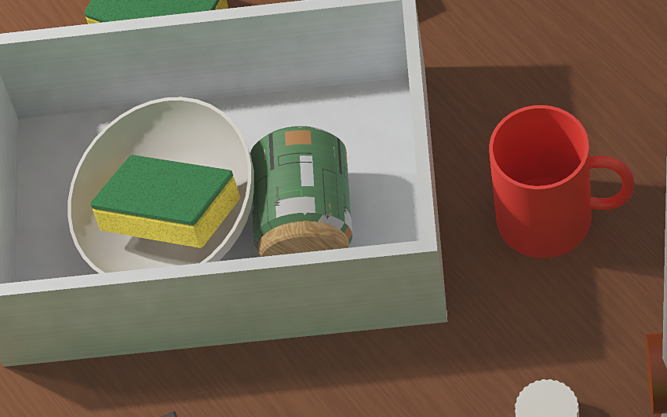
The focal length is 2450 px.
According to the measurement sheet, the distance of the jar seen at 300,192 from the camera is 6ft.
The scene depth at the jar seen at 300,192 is 6ft.
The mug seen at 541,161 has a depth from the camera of 6.2ft.
